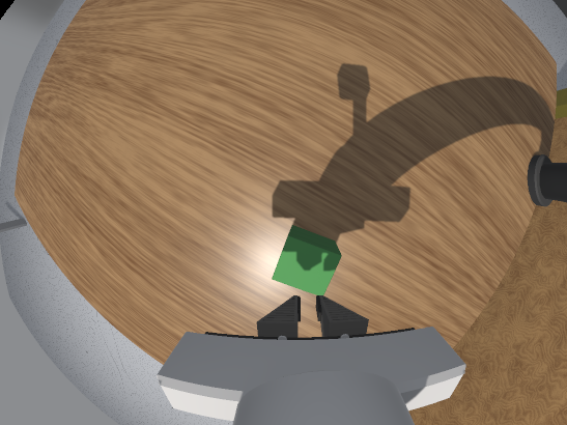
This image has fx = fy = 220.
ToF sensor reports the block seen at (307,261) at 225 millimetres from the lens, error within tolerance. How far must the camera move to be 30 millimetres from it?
That would be 195 millimetres.

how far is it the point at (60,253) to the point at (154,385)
2047 millimetres

